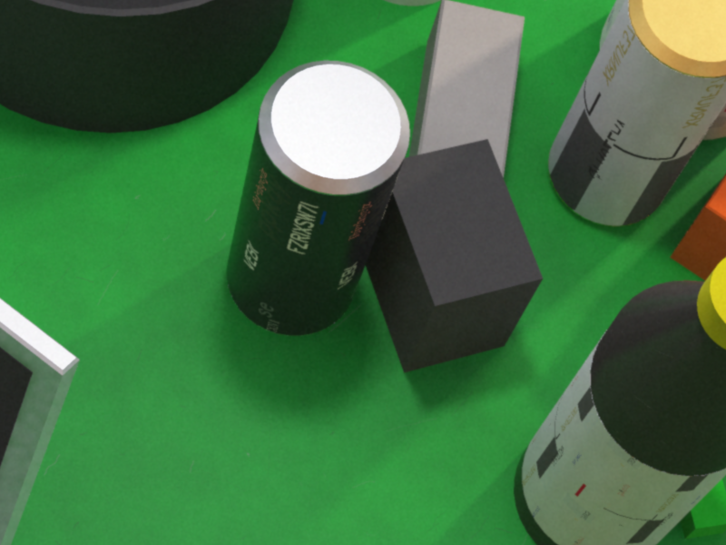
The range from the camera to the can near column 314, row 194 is 65 cm.
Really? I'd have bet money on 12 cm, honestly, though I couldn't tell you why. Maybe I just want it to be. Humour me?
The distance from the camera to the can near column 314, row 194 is 65 cm.
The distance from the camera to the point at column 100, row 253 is 77 cm.
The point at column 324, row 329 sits 77 cm from the camera.
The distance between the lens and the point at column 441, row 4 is 80 cm.
